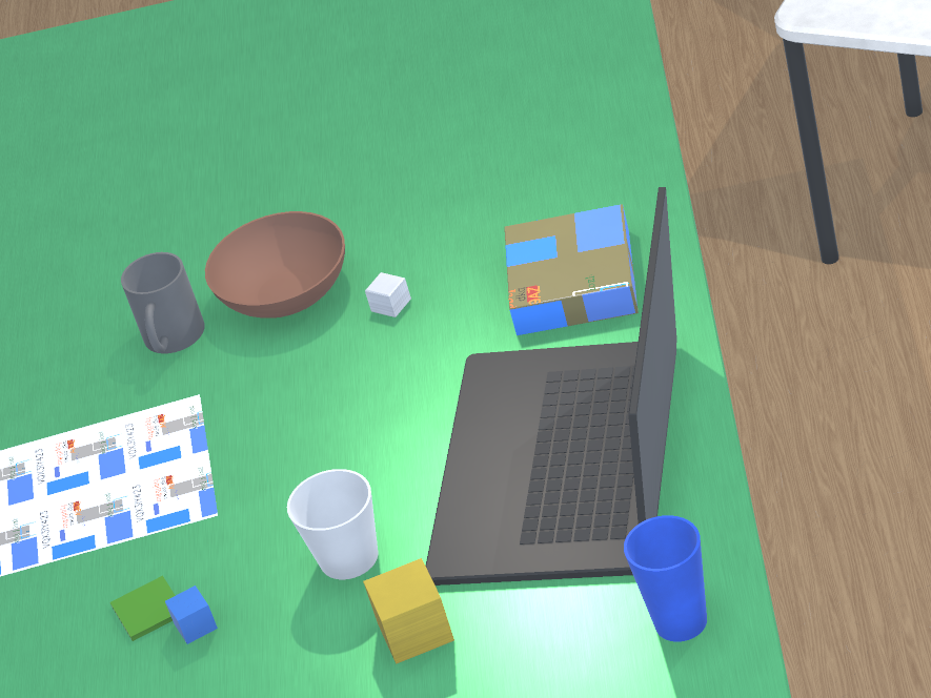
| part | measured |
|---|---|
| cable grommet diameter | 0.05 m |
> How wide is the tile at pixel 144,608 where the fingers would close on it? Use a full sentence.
For the tile at pixel 144,608, the width is 0.06 m.
